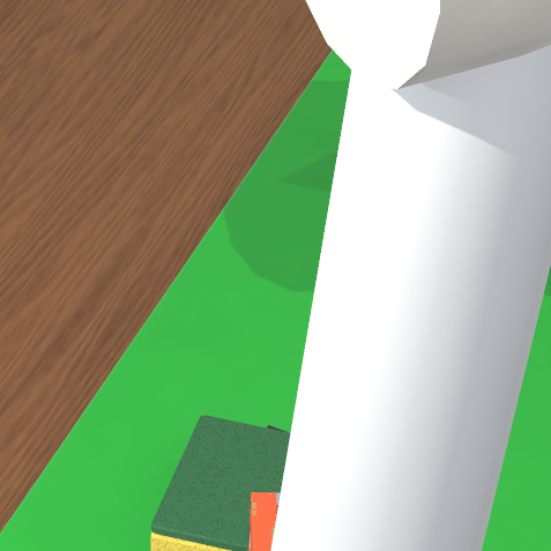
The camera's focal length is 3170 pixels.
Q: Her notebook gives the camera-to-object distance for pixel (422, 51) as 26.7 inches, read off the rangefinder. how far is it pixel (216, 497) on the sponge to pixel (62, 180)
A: 49.9 inches.
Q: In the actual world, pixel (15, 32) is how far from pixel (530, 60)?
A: 76.9 inches.
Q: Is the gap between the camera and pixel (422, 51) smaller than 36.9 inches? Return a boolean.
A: True
